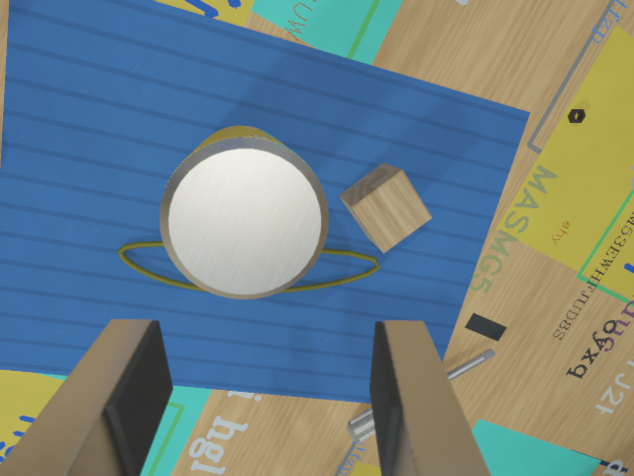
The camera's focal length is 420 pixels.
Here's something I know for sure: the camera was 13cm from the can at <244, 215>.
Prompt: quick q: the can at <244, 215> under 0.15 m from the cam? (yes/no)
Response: Yes

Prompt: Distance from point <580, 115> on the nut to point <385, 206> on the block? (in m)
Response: 0.137

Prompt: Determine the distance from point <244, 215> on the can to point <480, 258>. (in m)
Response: 0.185

